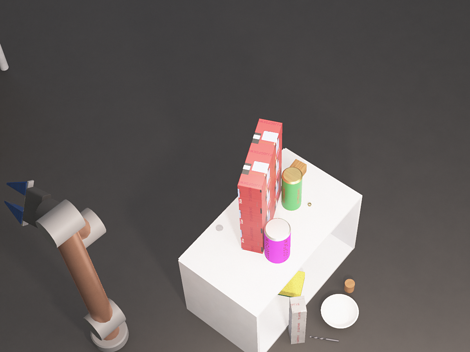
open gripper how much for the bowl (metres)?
0.1
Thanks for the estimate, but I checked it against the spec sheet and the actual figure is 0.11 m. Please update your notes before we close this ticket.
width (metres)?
0.11
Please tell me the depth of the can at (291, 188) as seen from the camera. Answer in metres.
2.57
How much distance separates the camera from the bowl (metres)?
2.82
